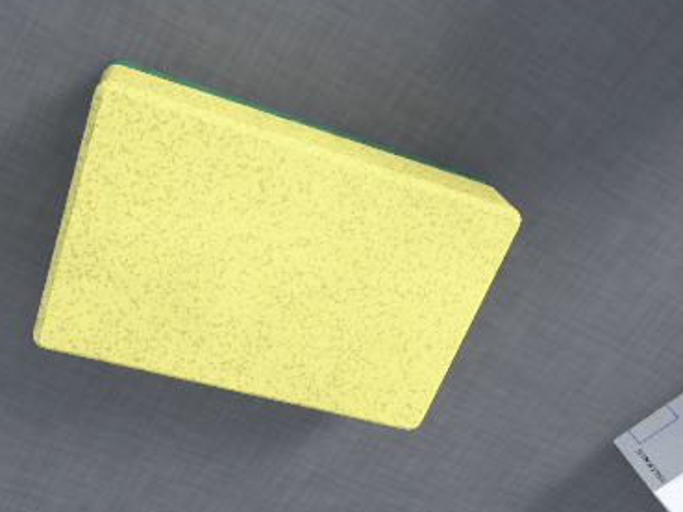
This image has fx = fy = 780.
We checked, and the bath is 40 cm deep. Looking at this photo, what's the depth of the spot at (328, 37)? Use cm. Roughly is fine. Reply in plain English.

Close to 21 cm.

